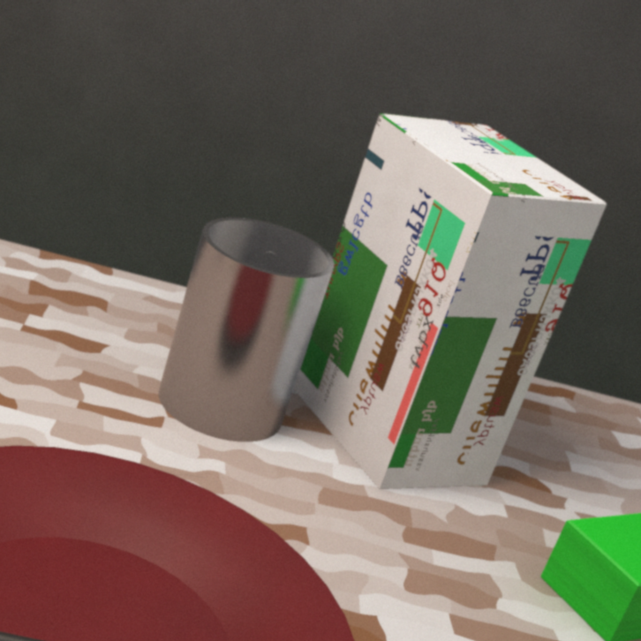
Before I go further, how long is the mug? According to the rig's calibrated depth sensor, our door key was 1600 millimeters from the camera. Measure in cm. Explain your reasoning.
Depth ≈ 65.8 cm
Edge pixels: (207, 435), (276, 224)
Span in pixels = √((276 - 207)² + (435 - 224)²) = 222 px
Focal length ≈ 1300 px
Real span = depth × span in pixels / focal length = 65.8 × 222 / 1300 = 11.2 cm
